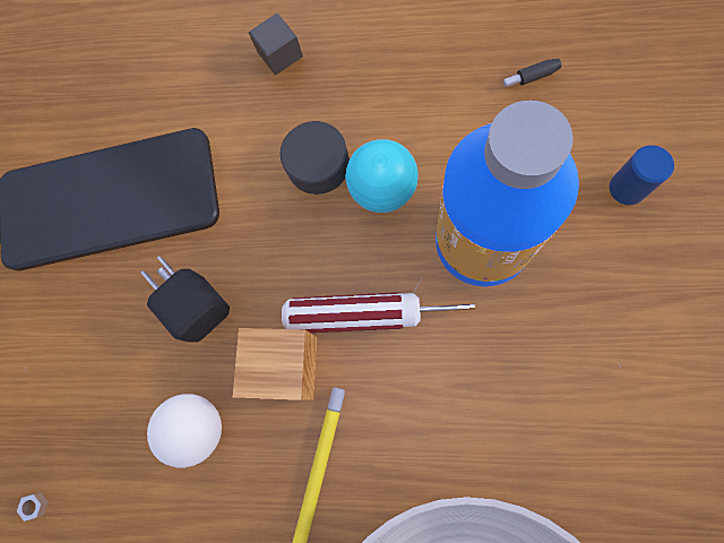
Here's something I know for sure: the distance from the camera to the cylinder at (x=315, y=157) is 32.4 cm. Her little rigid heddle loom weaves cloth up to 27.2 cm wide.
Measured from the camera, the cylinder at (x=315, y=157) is 32.4 cm away.
